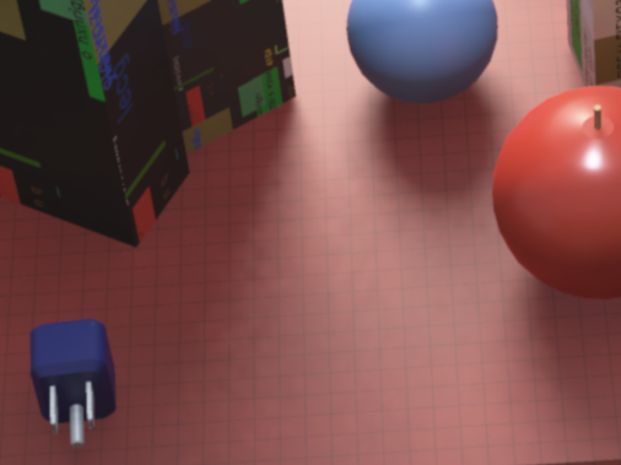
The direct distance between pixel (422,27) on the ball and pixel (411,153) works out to 0.053 metres.
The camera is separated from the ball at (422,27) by 1.101 metres.
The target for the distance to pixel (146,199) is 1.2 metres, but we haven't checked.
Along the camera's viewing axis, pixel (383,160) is 1.128 metres out.
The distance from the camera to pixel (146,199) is 1.105 metres.
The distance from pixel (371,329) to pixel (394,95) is 0.098 metres.
